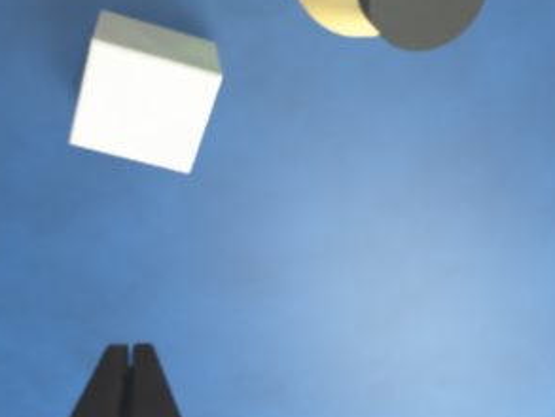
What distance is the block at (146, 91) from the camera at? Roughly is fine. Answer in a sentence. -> In camera coordinates, the block at (146, 91) has a depth of 12in.
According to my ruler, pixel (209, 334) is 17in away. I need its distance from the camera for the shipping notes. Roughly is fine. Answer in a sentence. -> Pixel (209, 334) is at a depth of 17in.
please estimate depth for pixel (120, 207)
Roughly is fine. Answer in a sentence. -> The distance between the lens and pixel (120, 207) is 15in.
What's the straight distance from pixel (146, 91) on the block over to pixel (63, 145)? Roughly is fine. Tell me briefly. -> Straight-line distance, pixel (146, 91) on the block to pixel (63, 145): 3in.
